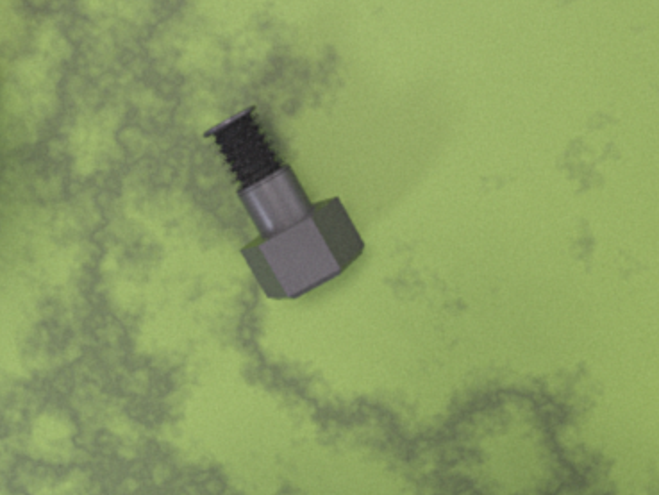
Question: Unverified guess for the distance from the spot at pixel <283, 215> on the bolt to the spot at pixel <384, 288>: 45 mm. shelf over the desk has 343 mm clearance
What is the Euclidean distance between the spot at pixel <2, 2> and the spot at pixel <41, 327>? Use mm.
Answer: Approx. 108 mm

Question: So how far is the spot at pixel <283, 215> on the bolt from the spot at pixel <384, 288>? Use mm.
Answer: Approx. 50 mm

